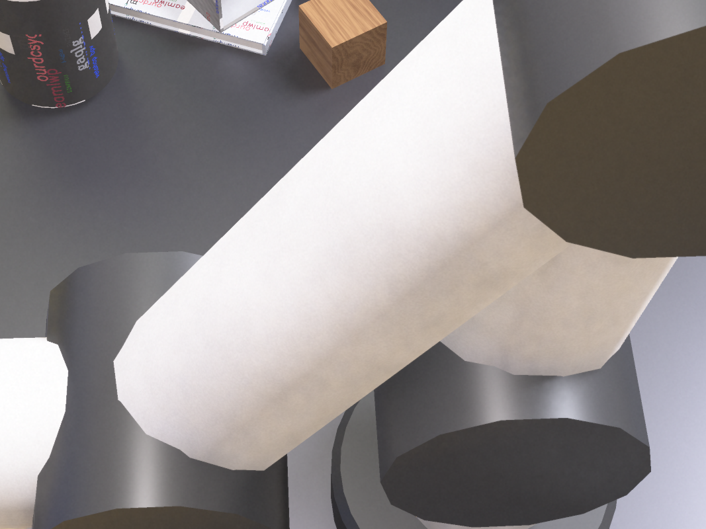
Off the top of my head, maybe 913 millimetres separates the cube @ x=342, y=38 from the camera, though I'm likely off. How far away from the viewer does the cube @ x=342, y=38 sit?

It's 738 millimetres away.

